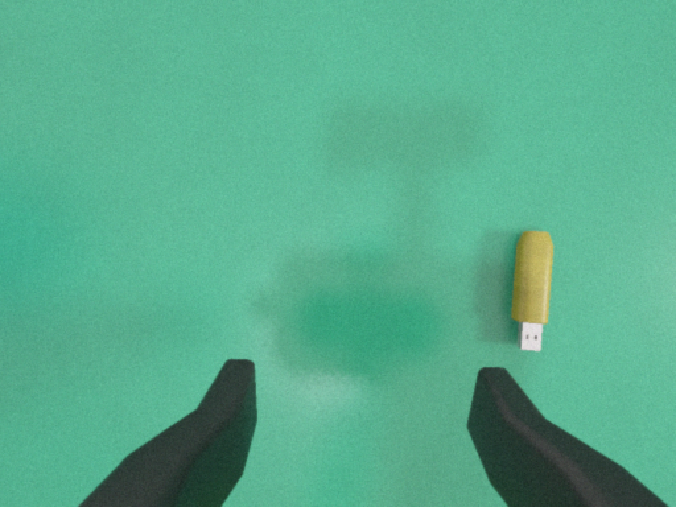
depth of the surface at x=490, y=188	17.2 centimetres
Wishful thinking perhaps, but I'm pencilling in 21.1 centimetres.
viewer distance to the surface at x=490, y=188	17.2 centimetres
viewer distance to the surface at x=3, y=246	18.7 centimetres
